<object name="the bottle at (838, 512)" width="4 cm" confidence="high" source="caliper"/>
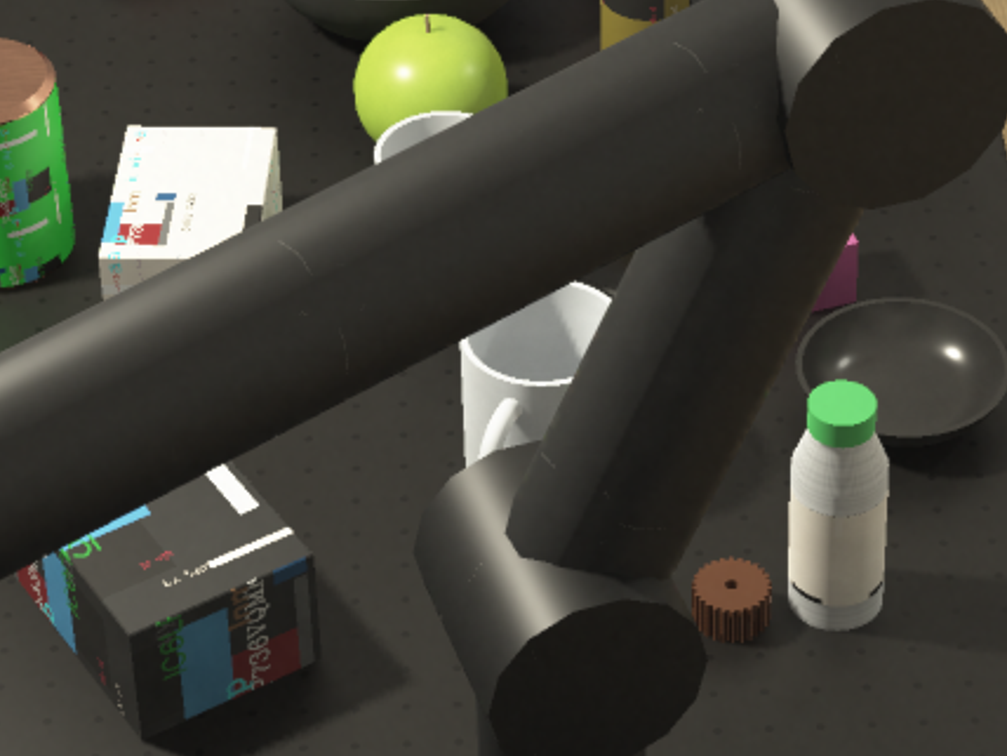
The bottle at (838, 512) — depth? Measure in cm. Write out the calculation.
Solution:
Physical size ~ 4.0 cm (as stated)
Endpoints: (792, 504), (886, 507)
Apparent size = sqrt((886 - 792)**2 + (507 - 504)**2) = 94 px
Focal length ~ 3730 px
Distance from the camera = focal length * physical size / apparent size = 3730 * 4.0 / 94 = 158.7 cm
